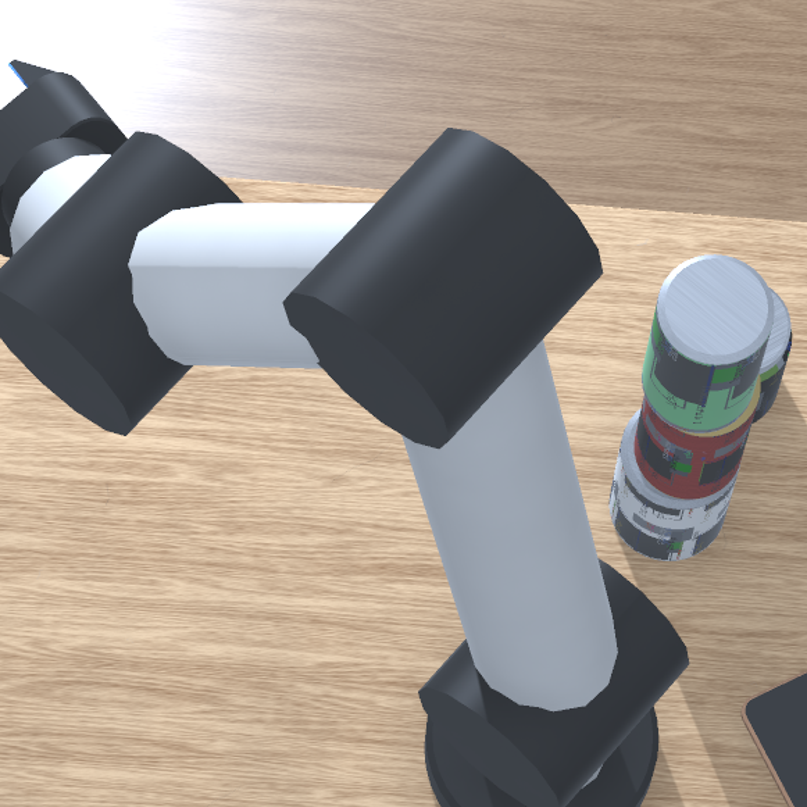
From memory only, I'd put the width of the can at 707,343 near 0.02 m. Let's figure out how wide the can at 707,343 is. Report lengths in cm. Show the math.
Depth ≈ 248.5 cm
Endpoints: (652, 330), (763, 358)
Size in pixels = √((763 − 652)² + (358 − 330)²) = 114 px
Focal length ≈ 4450 px
Actual size = depth × size in pixels / focal length = 248.5 × 114 / 4450 = 6.4 cm
